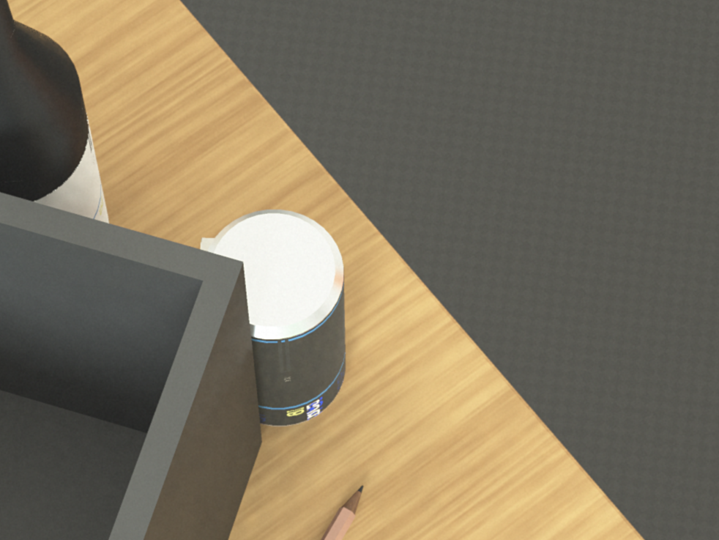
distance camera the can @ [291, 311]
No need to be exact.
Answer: 1.3 metres
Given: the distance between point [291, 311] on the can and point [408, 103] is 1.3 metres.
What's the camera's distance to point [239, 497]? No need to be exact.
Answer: 1.4 metres
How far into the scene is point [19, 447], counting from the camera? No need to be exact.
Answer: 1.4 metres
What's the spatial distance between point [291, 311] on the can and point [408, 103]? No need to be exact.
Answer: 1.3 metres
